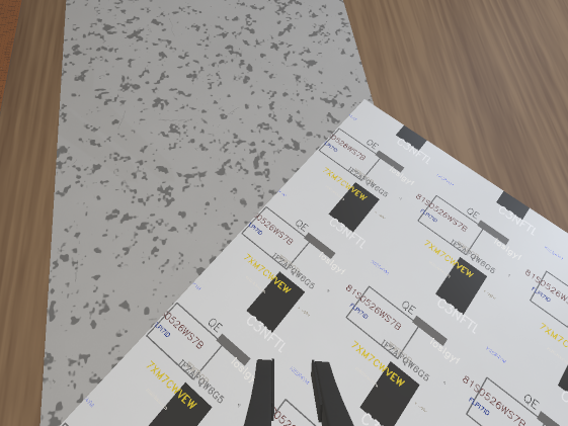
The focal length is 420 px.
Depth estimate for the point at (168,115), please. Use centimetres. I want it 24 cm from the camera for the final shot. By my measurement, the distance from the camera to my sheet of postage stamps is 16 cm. It's about 28.5cm away.
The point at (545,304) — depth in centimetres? Close to 25cm.
